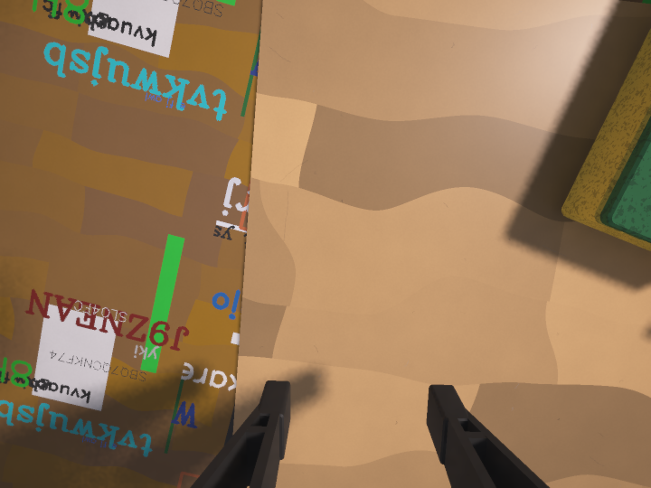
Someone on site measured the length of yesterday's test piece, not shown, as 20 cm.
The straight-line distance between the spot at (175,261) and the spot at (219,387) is 6.3 cm.
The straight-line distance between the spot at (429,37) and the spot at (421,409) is 16.6 cm.
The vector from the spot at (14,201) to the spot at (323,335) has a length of 14.8 cm.
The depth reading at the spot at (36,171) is 17.4 cm.
